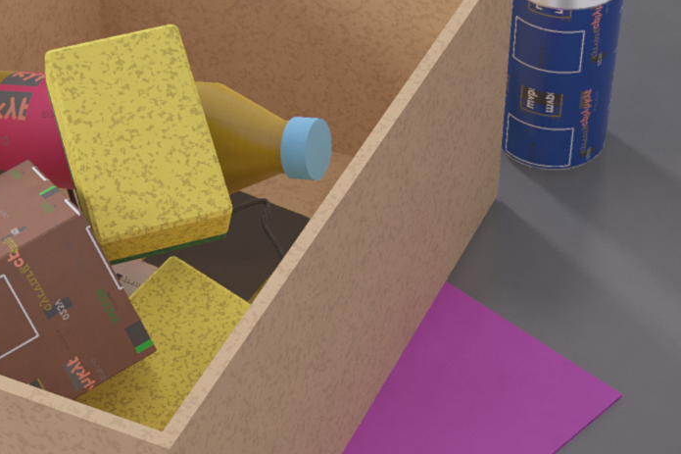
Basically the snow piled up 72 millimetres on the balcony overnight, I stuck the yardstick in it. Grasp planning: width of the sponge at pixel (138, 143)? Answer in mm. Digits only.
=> 67
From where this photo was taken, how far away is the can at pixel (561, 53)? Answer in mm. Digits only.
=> 1051
